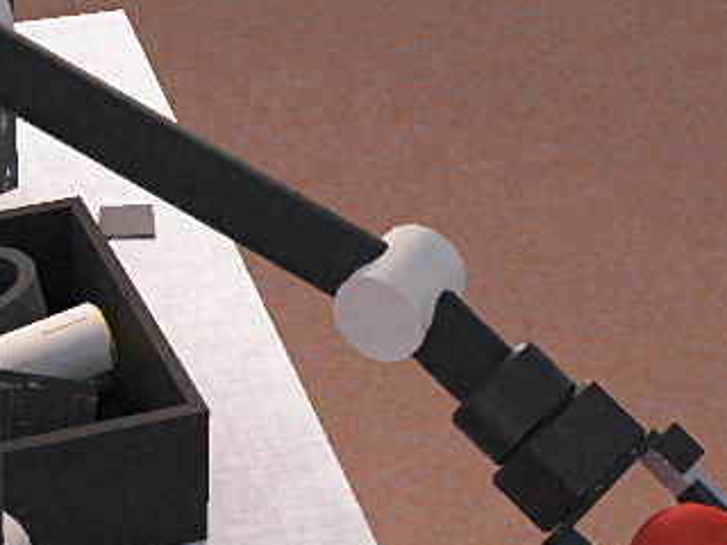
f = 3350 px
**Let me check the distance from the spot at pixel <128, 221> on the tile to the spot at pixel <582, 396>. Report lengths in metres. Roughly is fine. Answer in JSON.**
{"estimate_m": 1}

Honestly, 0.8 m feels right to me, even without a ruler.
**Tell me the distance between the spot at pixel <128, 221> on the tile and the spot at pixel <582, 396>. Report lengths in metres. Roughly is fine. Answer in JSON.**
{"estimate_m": 1}

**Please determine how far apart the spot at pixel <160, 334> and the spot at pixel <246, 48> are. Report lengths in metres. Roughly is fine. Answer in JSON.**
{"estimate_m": 2.2}

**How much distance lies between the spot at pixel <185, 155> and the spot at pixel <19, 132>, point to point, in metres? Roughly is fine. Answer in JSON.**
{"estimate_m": 1}

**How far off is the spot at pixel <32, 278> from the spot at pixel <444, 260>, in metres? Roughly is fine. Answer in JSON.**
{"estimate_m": 0.7}

